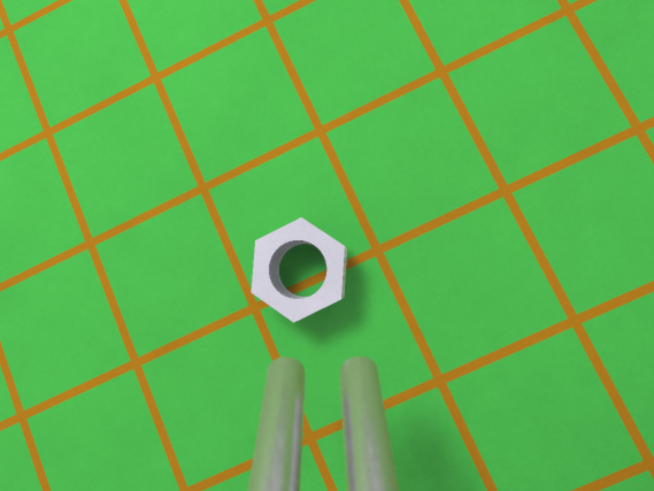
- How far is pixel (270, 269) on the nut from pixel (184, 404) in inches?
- 2.6 in.
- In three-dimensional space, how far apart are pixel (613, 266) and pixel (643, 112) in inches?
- 2.3 in.
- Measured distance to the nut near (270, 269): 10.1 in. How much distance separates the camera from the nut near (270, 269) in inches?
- 10.1 in.
